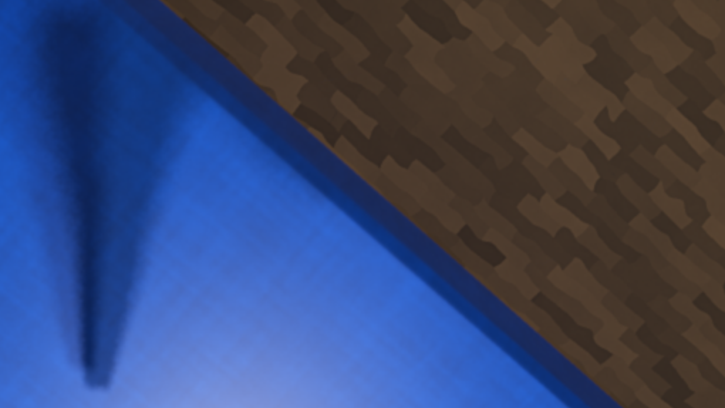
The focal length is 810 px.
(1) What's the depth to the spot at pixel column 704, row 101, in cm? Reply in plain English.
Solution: The distance between the lens and the spot at pixel column 704, row 101 is 93 centimetres.
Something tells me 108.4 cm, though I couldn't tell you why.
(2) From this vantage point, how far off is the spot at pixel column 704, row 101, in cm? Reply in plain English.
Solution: The depth of the spot at pixel column 704, row 101 is 93 centimetres.
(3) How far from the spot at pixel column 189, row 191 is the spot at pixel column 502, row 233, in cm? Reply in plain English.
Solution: Between the spot at pixel column 502, row 233 and the spot at pixel column 189, row 191, the distance is 86.4 centimetres.
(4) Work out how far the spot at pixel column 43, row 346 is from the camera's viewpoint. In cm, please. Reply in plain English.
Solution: Seen from the camera, the spot at pixel column 43, row 346 lies at a depth of 12.7 centimetres.
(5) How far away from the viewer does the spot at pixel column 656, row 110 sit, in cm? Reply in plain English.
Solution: The spot at pixel column 656, row 110 has a depth from the camera of 93.2 centimetres.
